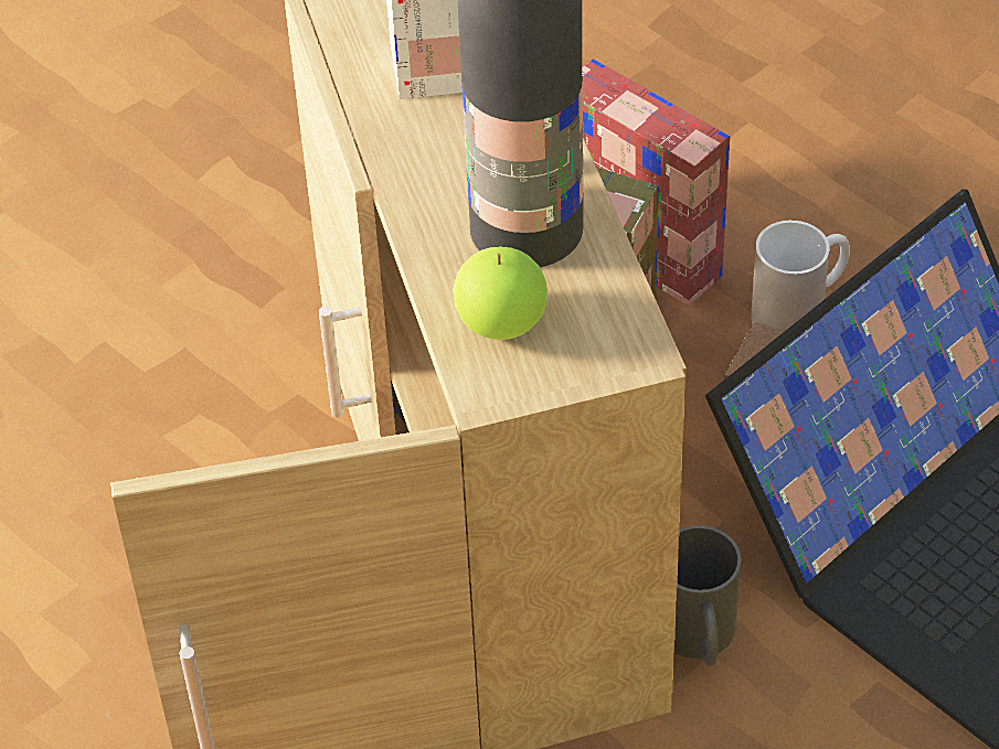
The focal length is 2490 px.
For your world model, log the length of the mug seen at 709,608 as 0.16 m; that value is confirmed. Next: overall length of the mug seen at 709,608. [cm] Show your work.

True size ≈ 16.0 cm (as stated)
There's nothing to calculate: the length is 16.0 cm.
